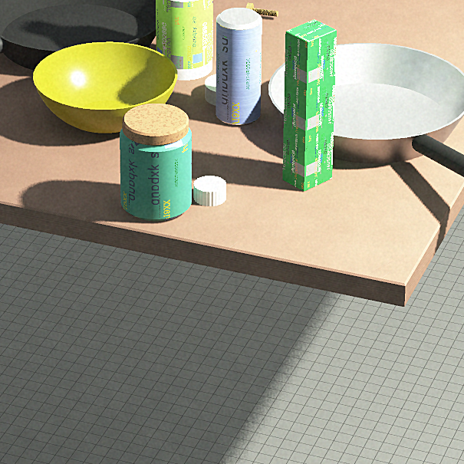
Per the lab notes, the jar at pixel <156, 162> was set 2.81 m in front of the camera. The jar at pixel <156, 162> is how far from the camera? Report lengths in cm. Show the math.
Distance ~ 281.0 cm (from the question)
So the depth is 281.0 cm.
